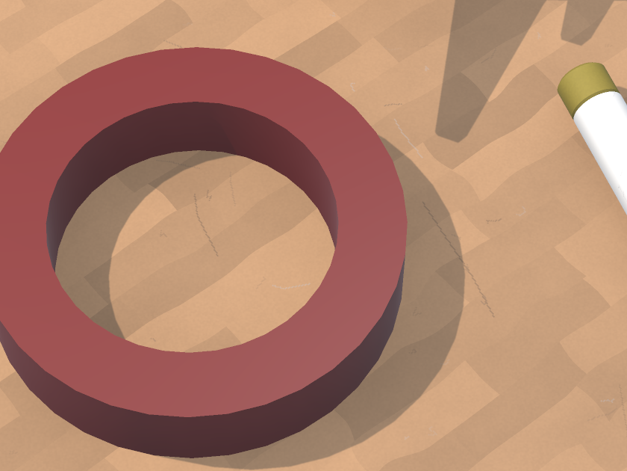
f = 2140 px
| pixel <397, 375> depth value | 56.3 centimeters |
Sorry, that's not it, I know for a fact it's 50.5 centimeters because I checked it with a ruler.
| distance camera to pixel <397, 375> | 50.5 centimeters |
